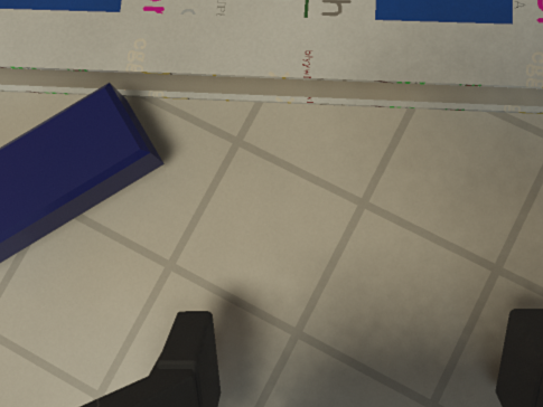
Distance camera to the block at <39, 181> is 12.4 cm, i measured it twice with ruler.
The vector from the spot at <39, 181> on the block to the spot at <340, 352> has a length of 8 cm.
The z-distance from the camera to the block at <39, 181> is 12.4 cm.
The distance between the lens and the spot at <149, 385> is 9.2 cm.
